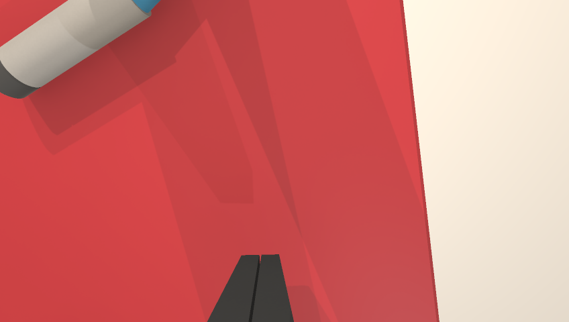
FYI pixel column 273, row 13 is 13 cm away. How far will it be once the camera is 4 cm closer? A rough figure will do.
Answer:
9 cm.
